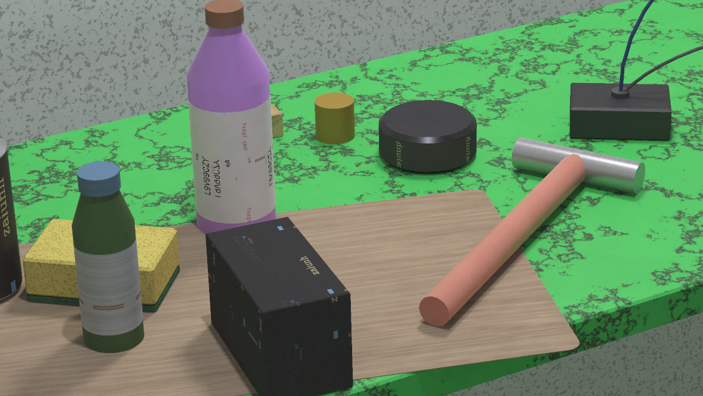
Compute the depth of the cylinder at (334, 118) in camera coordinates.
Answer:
1.65 m
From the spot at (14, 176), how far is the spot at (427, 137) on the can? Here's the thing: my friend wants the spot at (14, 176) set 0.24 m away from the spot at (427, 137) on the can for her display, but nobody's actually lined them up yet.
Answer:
0.36 m
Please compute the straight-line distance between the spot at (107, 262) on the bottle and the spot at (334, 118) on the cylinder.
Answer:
0.38 m
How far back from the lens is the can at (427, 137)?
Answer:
1.59 m
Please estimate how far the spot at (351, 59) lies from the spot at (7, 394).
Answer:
0.82 m
